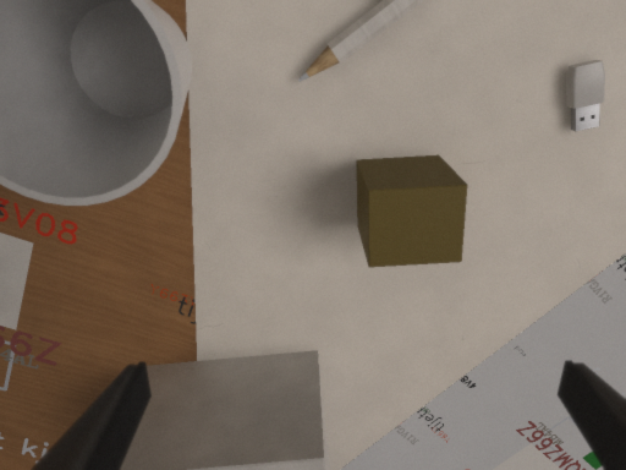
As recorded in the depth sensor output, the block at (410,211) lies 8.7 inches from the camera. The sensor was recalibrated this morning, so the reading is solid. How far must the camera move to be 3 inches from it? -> That comes to 5.7 inches.
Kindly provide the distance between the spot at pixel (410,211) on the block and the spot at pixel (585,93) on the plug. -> I get 4.2 inches.
